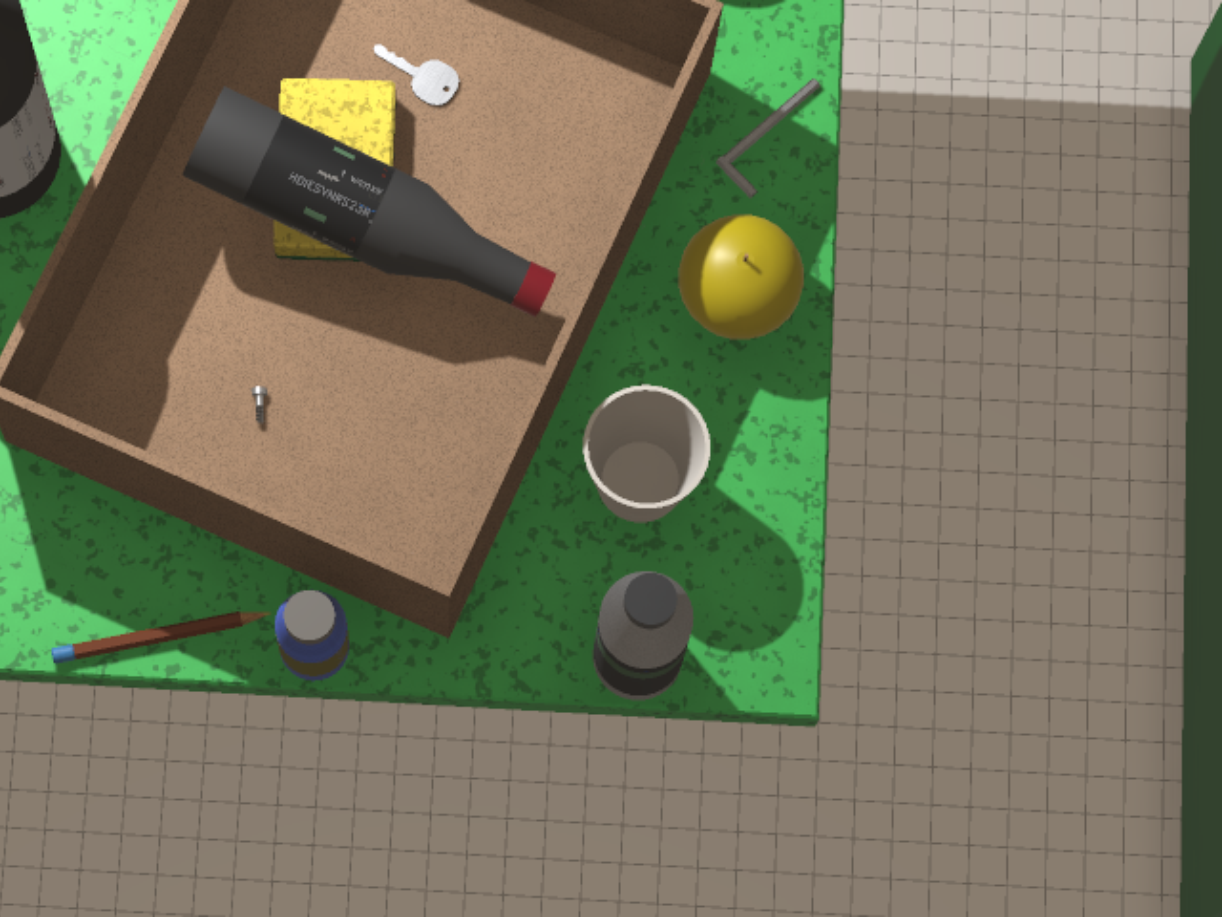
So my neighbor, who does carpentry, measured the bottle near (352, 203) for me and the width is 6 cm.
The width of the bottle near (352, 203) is 6 cm.
